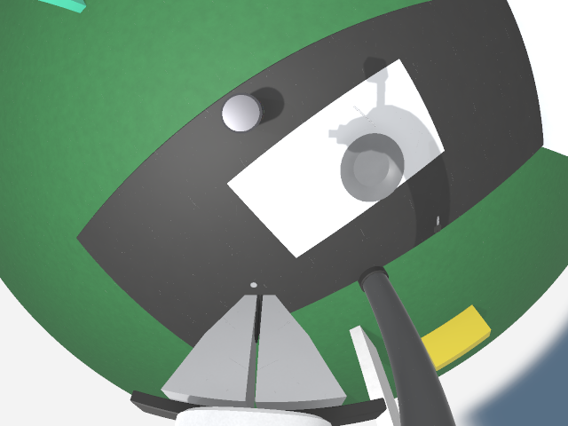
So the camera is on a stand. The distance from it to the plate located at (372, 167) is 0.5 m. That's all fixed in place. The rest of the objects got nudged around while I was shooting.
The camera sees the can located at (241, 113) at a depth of 0.335 m.
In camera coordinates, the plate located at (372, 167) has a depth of 0.5 m.
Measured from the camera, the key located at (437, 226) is 0.585 m away.
